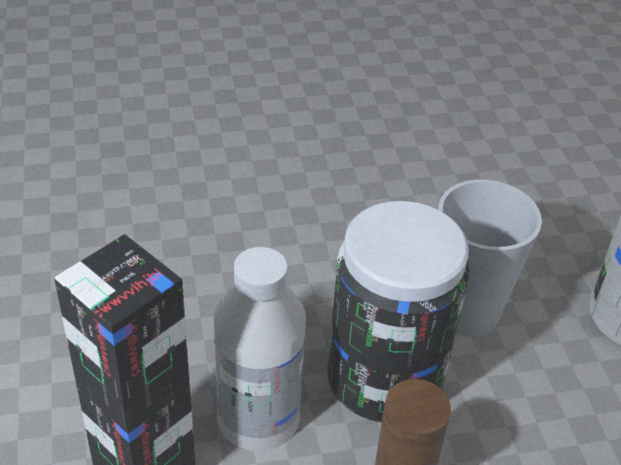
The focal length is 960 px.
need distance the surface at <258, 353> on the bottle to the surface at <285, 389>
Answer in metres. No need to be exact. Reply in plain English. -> Around 0.04 m, point to point.
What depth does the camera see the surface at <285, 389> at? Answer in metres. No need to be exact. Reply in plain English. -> About 0.59 m.
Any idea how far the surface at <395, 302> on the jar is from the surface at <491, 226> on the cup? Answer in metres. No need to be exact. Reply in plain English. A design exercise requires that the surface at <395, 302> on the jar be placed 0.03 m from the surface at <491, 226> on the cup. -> approx 0.16 m
